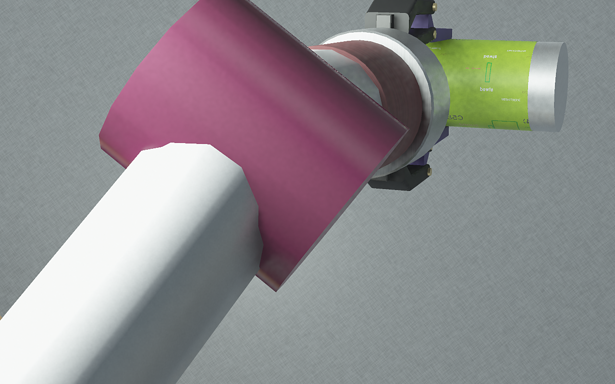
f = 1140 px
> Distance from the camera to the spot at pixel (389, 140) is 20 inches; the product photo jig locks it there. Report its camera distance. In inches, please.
It's 20 inches.
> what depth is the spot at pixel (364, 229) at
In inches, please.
Depth: 78.6 inches.
